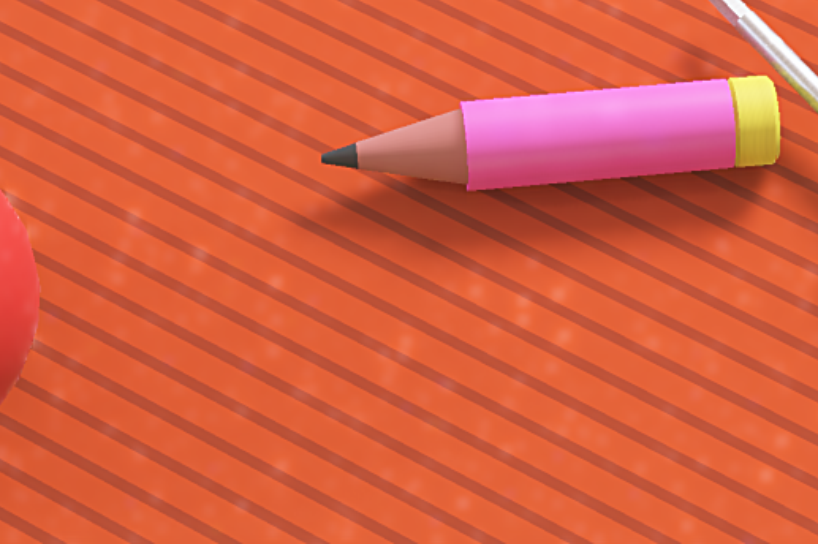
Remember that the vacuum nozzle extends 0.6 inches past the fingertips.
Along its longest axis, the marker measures 3.6 inches.
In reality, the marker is 0.7 inches wide.
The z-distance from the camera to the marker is 27.3 inches.
